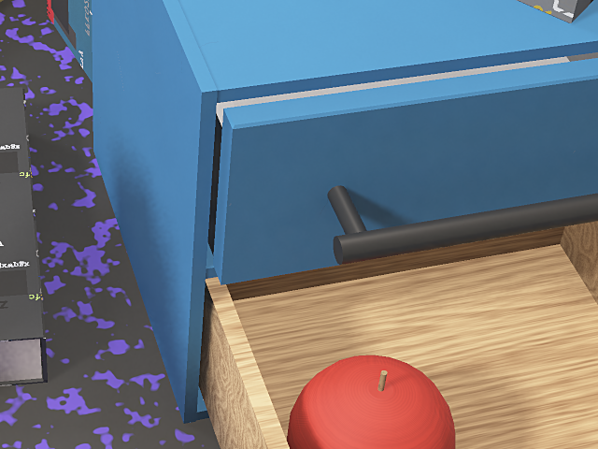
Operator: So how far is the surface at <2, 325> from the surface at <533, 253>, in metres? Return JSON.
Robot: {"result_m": 0.271}
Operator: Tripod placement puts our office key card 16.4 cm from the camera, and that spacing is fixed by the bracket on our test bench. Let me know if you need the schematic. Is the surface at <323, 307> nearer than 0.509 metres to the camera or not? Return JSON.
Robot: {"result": false}
